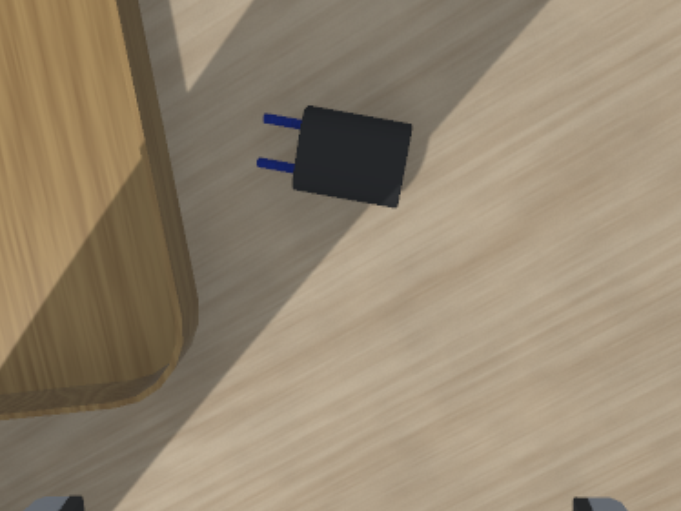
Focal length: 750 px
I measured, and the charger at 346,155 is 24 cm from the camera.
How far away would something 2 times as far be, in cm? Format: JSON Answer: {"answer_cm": 48}
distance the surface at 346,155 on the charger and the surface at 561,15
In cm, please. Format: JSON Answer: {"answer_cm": 8.4}
